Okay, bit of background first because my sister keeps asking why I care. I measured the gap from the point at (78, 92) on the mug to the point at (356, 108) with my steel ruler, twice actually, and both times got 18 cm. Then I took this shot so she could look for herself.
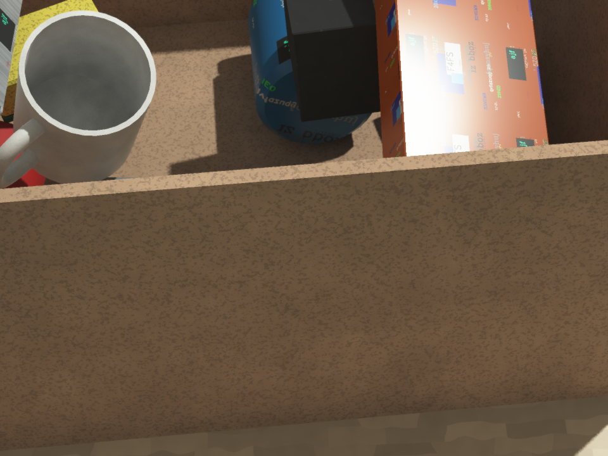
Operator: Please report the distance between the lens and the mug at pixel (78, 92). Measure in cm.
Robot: 69.6 centimetres from the camera.
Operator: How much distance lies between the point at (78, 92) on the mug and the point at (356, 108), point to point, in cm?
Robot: The answer is 18 centimetres.
